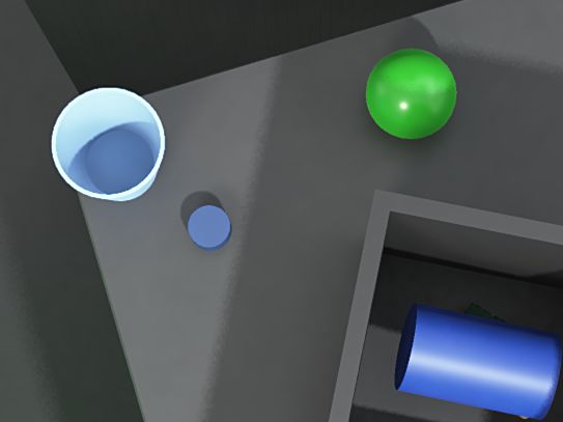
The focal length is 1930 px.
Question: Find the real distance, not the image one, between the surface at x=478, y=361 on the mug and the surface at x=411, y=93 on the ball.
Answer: 0.23 metres

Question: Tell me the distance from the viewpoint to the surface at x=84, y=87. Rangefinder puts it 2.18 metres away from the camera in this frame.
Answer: 2.18 metres

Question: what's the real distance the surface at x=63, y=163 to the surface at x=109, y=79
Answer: 0.64 metres

